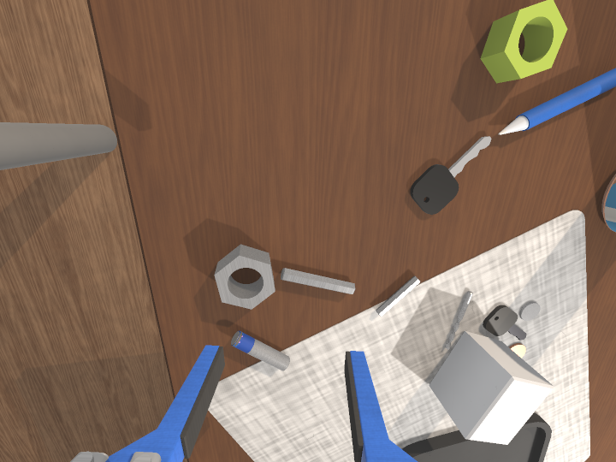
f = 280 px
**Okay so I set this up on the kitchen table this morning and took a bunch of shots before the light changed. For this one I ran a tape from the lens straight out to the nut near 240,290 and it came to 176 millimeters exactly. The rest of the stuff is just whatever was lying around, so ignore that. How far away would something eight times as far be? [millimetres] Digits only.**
1408

